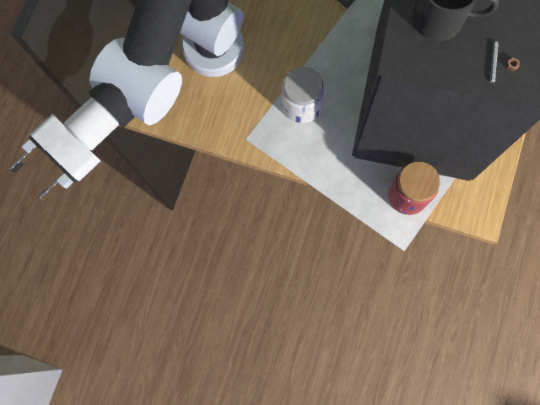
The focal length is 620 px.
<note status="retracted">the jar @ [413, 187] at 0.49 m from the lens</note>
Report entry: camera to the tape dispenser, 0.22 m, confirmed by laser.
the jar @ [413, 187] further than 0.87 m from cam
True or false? true
